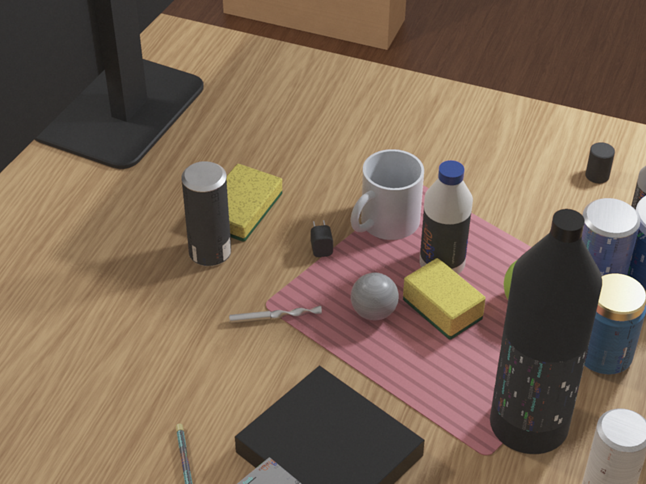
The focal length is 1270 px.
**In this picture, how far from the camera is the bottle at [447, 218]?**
149.6 centimetres

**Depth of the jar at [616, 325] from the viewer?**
139.4 centimetres

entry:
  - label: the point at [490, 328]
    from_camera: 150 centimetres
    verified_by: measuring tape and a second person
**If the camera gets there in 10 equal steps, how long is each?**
15 centimetres

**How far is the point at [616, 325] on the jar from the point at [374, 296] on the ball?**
27.6 centimetres

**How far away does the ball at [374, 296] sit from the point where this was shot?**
147 centimetres

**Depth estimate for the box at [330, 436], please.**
135.3 centimetres

